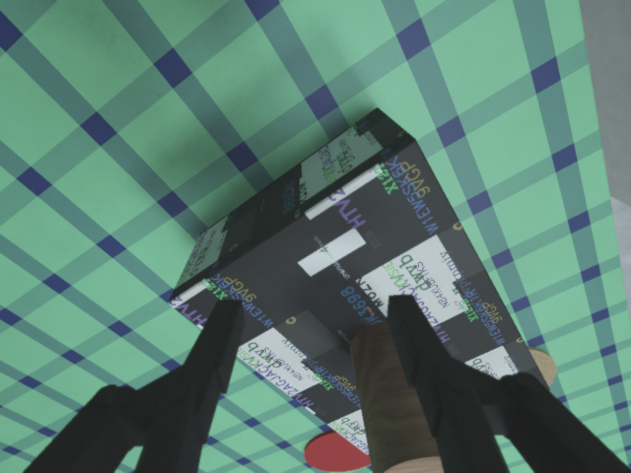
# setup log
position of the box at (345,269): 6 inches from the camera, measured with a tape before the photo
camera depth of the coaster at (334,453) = 14 inches
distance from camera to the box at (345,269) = 6 inches
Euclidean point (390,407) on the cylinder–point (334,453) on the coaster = 11 inches
